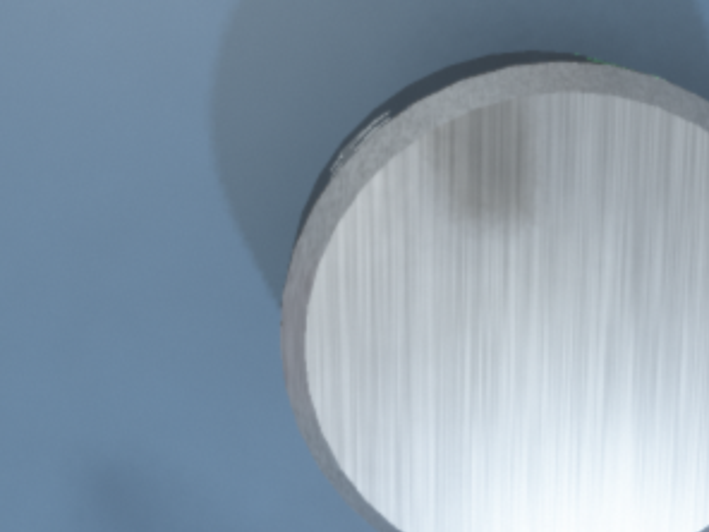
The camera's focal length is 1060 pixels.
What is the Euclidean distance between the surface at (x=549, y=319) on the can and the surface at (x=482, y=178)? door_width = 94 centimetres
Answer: About 2.4 centimetres
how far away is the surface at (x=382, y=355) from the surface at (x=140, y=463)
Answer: About 6.6 centimetres
